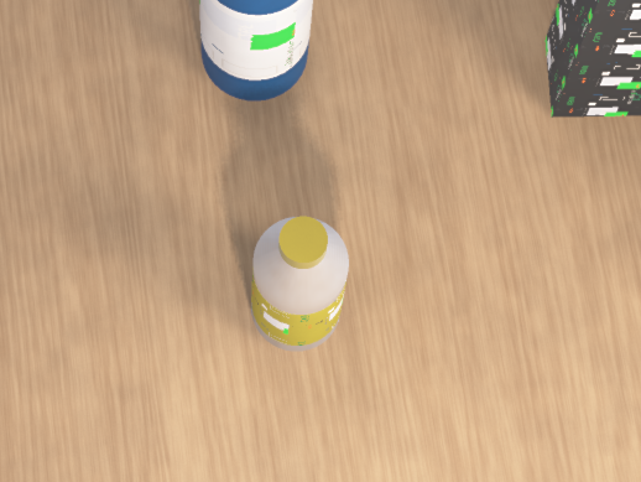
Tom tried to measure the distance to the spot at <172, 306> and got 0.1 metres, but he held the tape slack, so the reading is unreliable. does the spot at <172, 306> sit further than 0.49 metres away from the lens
Yes.
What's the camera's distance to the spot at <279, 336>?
1.39 metres.
